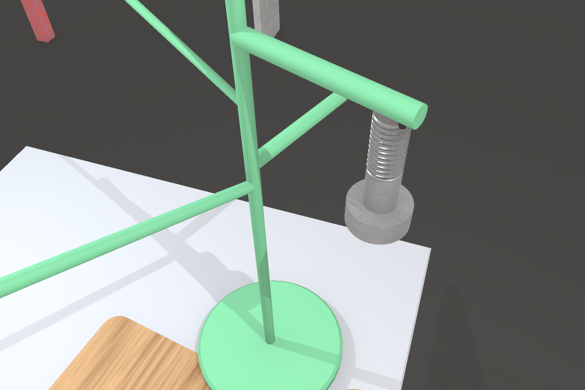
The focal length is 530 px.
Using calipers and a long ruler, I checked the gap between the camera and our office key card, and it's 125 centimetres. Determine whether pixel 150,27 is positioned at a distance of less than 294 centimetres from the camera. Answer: yes
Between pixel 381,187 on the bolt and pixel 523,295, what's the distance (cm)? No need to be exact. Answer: roughly 133 centimetres
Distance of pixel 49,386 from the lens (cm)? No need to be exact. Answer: roughly 53 centimetres
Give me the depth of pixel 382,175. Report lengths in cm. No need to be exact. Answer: roughly 27 centimetres
